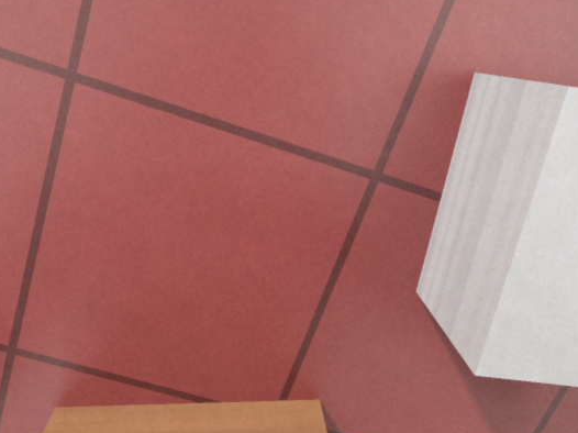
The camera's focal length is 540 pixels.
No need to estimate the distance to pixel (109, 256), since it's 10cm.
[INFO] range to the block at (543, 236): 8cm.
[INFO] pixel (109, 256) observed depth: 10cm.
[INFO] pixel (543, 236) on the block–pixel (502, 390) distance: 5cm.
